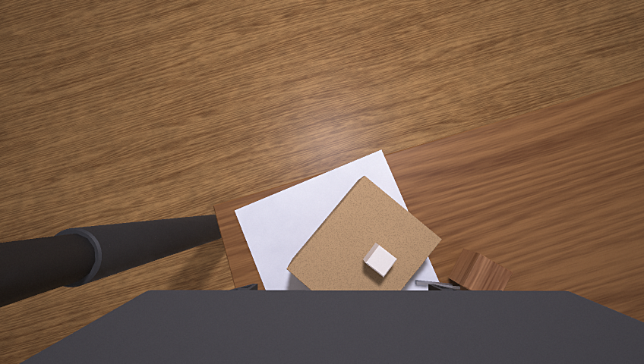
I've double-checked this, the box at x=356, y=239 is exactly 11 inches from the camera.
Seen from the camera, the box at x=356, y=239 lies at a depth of 11 inches.
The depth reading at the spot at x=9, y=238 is 34 inches.
